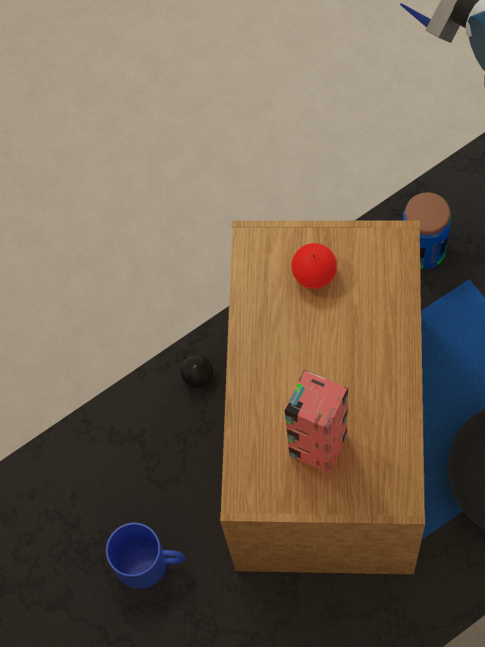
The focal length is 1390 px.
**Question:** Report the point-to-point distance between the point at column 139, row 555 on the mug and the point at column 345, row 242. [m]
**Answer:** About 0.64 meters apart.

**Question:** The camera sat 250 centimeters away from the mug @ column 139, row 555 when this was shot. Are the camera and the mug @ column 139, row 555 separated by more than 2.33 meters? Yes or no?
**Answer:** Yes.

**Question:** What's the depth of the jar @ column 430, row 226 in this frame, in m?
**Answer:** 2.54 meters from the camera.

